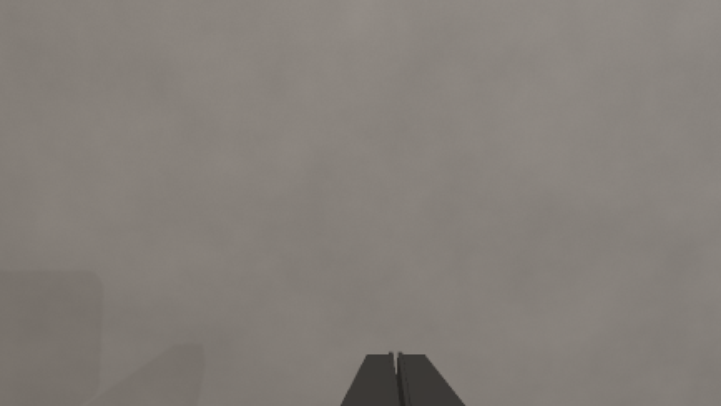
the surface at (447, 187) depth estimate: 0.26 meters
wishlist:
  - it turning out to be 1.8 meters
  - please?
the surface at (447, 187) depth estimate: 0.26 meters
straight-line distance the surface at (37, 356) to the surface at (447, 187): 0.226 meters
